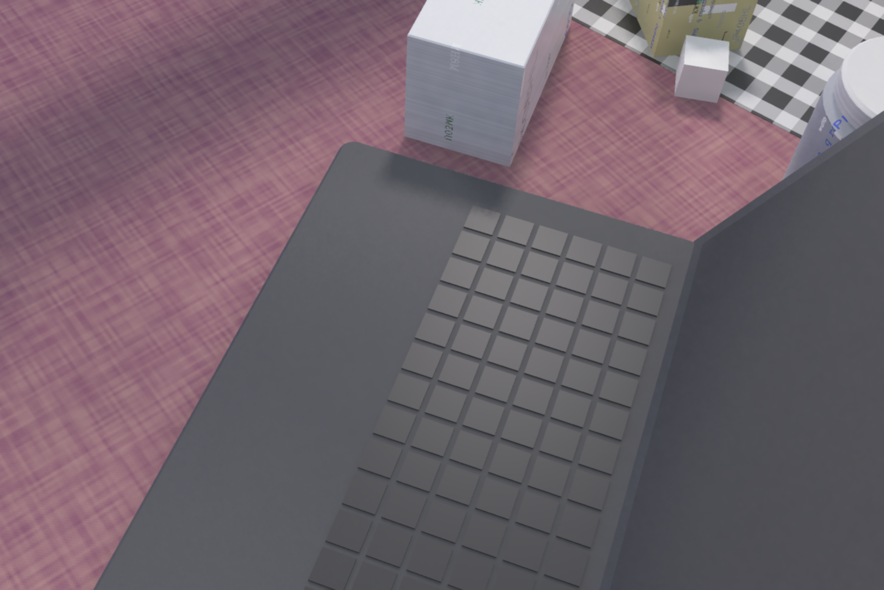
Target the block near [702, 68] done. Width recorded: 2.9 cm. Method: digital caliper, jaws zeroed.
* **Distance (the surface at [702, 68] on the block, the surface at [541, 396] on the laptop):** 24.3 cm
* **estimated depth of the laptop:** 52.5 cm
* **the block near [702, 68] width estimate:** 2.9 cm
